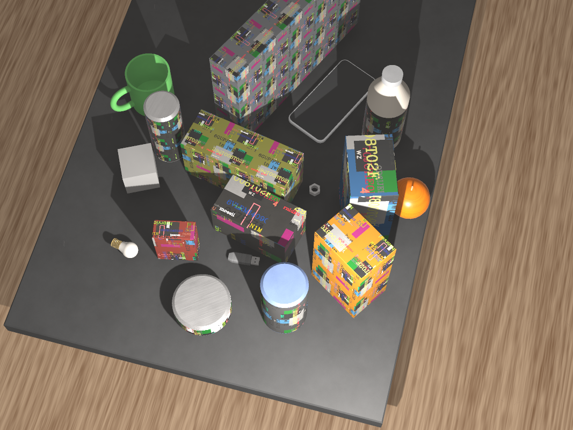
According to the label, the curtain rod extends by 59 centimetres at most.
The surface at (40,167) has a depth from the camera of 242 centimetres.
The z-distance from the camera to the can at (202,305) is 142 centimetres.
